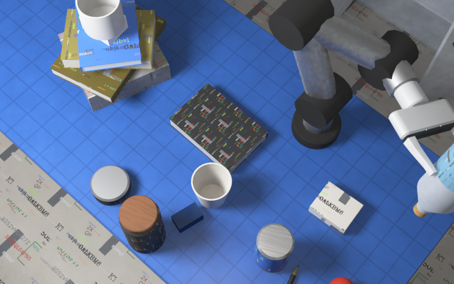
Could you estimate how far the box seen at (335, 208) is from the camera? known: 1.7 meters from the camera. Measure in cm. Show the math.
Depth ≈ 170.0 cm (given)
No estimate is needed, so the answer is 170.0 cm.
